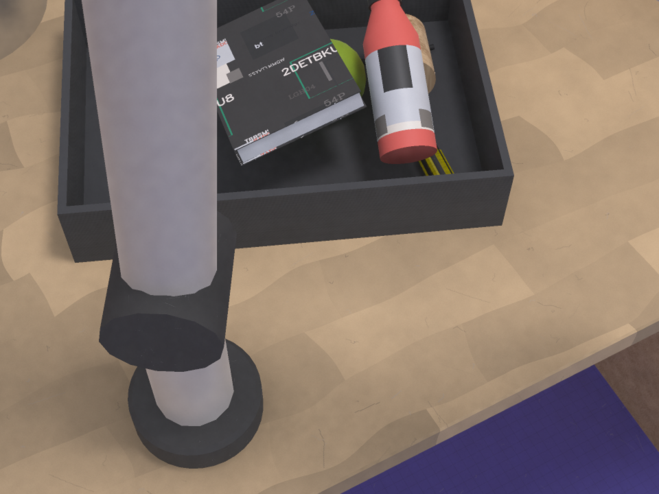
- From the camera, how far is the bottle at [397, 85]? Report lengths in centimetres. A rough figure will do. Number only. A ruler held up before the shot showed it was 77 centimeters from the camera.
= 77
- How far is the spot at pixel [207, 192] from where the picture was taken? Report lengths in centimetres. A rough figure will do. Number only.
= 50
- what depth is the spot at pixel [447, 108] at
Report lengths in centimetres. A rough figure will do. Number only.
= 87
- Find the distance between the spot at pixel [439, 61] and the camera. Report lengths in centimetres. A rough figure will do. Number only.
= 90
